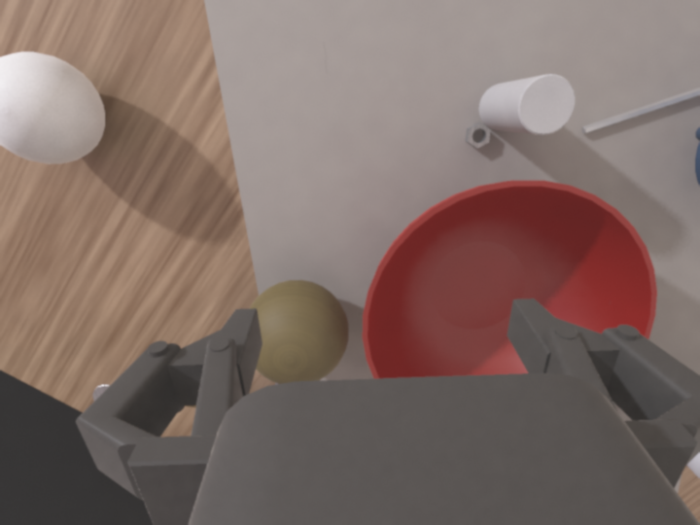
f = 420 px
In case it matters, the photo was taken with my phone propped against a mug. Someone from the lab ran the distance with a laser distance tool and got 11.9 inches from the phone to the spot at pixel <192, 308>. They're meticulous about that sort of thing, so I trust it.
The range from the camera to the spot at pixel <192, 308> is 11.9 inches.
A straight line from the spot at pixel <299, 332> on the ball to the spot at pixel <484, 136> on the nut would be 6.4 inches long.
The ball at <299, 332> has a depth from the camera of 9.4 inches.
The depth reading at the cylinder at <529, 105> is 7.8 inches.
